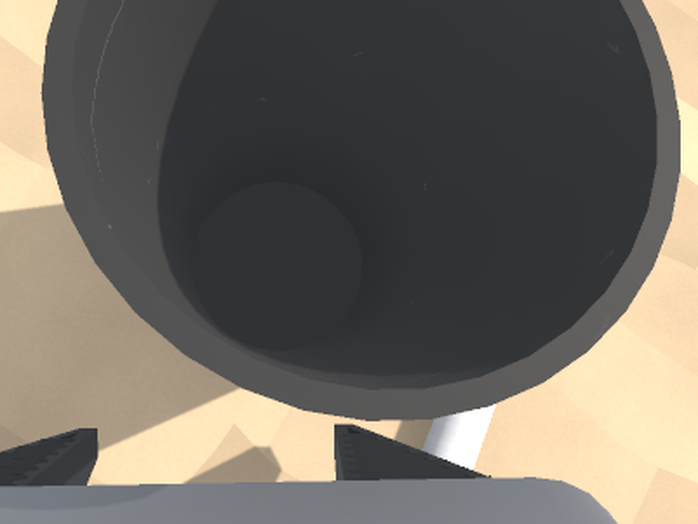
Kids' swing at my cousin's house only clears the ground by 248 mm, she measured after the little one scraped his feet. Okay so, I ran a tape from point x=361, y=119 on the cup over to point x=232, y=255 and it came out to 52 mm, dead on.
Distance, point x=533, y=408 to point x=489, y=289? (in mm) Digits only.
91
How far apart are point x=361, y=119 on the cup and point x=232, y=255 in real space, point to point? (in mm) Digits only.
52
